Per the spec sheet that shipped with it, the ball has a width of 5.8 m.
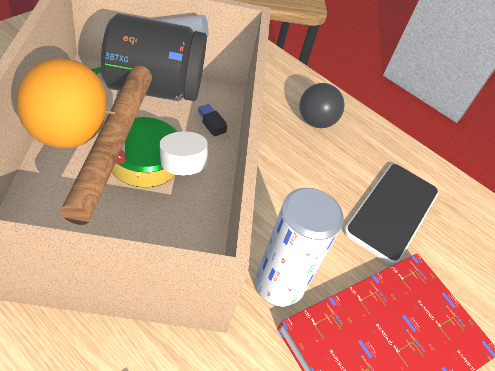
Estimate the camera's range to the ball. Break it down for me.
5.8 m can't be right, so I'll go by the picture.
Physical span ≈ 5.8 cm
Opposite edges: (301, 95), (341, 115)
Span in pixels = √((341 - 301)² + (115 - 95)²) = 45 px
Focal length ≈ 500 px
Distance = focal length · physical span / span in pixels = 500 · 5.8 / 45 = 64.4 cm
